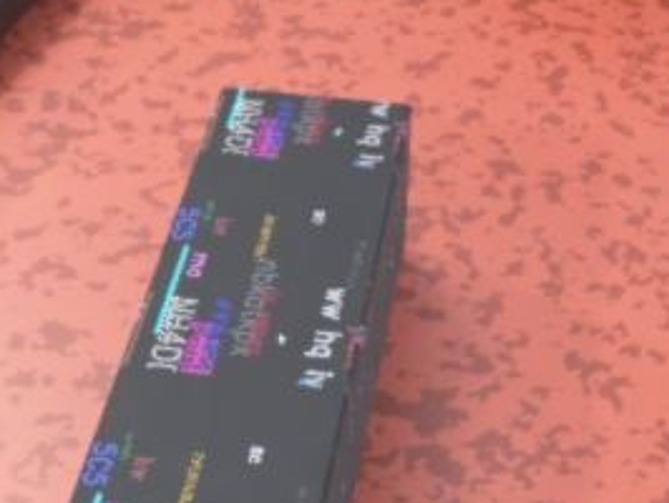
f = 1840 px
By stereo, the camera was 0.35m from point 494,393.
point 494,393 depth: 0.35m.
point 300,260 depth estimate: 0.32m.
